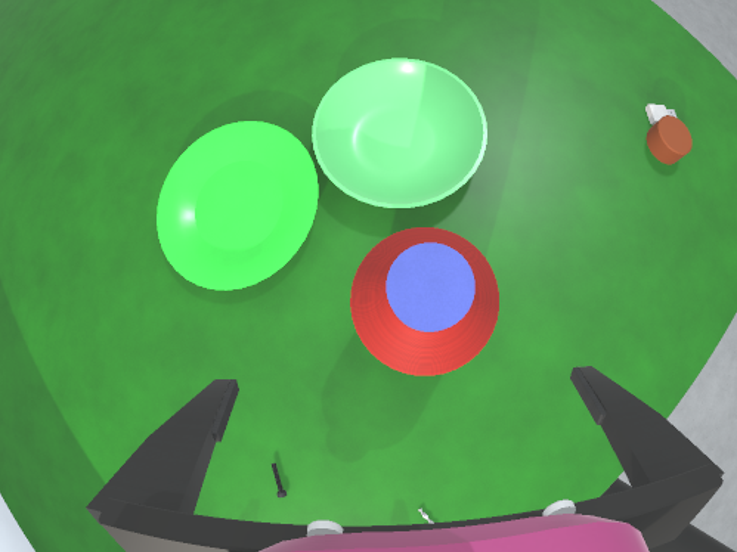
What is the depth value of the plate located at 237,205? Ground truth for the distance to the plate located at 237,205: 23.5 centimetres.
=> 23.5 centimetres
